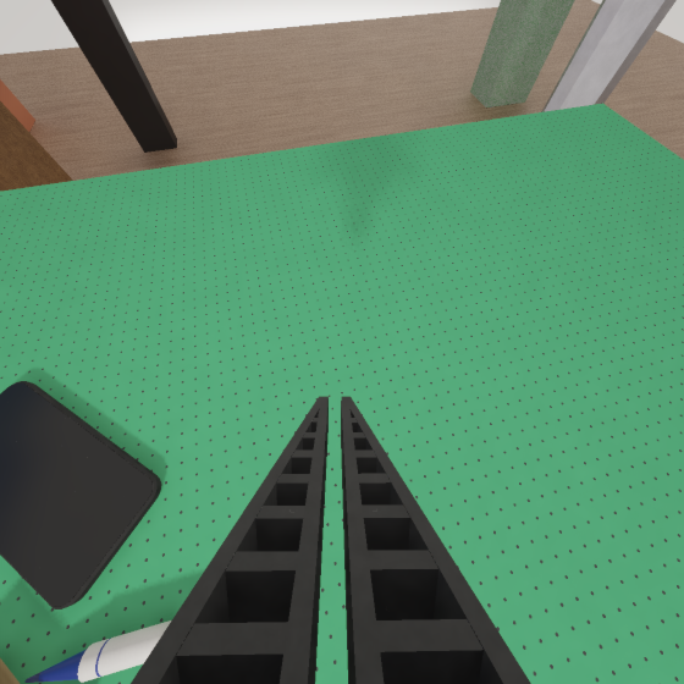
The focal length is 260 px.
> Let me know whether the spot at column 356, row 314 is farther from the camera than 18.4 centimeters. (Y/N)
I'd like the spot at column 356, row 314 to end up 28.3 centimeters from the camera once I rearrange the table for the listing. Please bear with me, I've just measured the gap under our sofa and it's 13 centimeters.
Y
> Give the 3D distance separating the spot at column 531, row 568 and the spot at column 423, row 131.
Approx. 51.1 centimeters
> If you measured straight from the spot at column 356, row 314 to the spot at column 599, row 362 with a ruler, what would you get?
Approx. 21.5 centimeters
